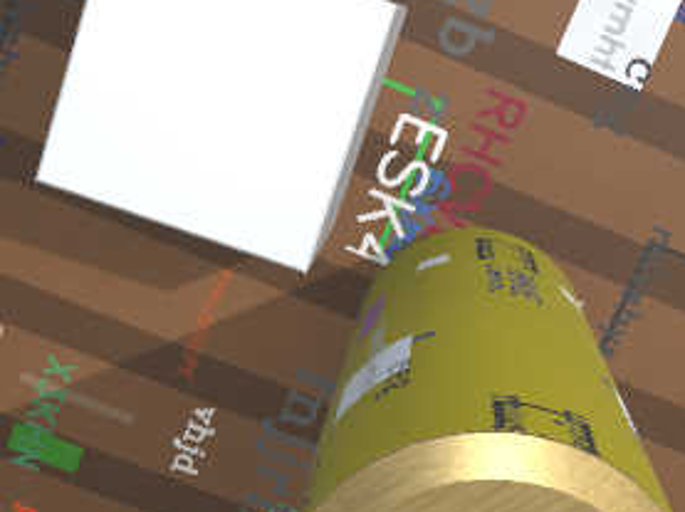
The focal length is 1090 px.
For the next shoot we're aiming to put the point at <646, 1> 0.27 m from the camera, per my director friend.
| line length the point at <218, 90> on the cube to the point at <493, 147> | 0.07 m |
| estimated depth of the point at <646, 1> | 0.24 m |
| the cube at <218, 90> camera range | 0.2 m |
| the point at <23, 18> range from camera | 0.25 m |
